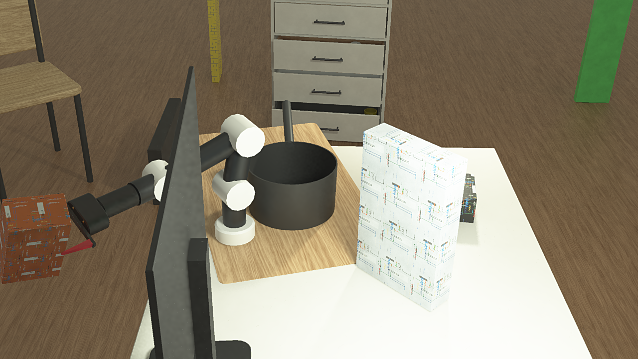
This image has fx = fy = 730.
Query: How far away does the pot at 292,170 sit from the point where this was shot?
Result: 1.71 m, roughly.
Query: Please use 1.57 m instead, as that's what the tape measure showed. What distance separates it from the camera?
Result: That's 1.57 m.
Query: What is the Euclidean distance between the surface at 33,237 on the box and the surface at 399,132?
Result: I get 0.6 m.
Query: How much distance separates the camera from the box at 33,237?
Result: Depth: 1.12 m.
